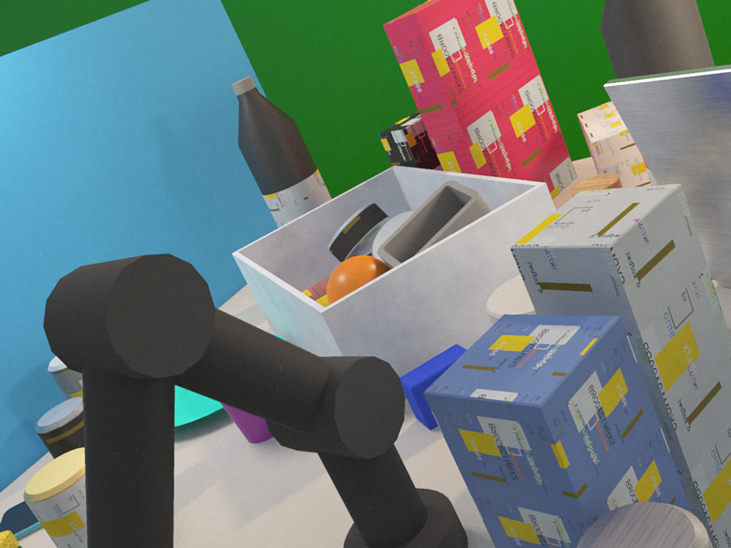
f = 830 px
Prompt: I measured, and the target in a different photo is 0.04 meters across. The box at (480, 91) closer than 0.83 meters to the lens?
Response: No

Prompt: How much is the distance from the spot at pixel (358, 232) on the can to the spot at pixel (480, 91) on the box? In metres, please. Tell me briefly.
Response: I get 0.24 meters.

